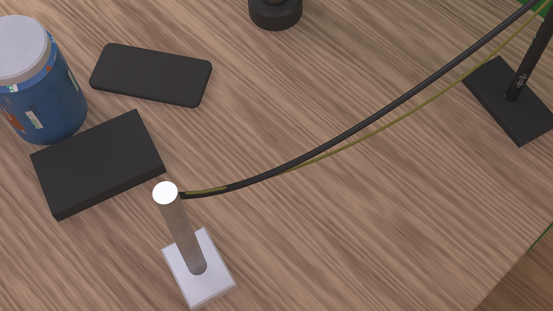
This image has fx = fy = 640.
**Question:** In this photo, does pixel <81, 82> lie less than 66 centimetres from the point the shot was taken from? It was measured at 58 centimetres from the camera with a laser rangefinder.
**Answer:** Yes

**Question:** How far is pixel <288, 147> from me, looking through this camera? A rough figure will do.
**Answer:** 54 centimetres

